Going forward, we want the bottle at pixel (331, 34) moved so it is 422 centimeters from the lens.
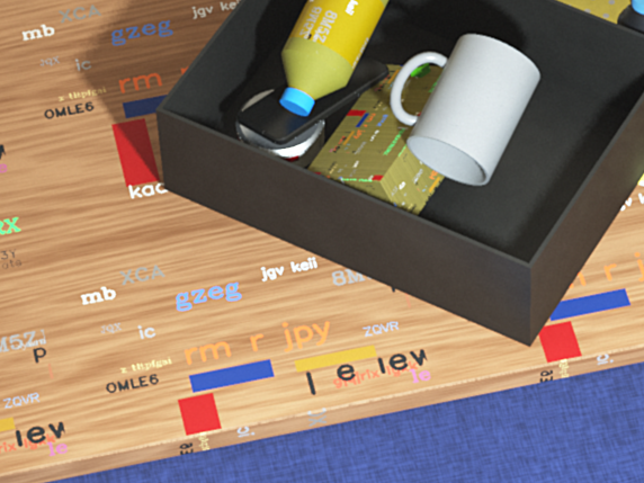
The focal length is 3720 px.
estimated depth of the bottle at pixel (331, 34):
353 centimeters.
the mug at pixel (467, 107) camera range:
345 centimeters.
